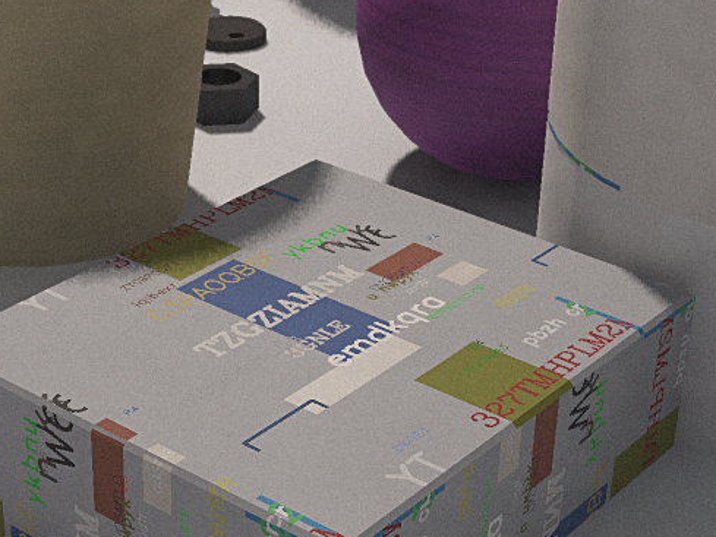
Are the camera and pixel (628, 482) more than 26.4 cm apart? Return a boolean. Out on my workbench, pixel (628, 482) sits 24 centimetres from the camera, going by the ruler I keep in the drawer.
false

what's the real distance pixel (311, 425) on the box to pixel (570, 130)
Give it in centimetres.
6.9 cm

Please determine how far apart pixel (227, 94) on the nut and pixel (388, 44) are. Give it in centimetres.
5 cm

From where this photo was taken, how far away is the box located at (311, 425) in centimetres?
20.5 cm

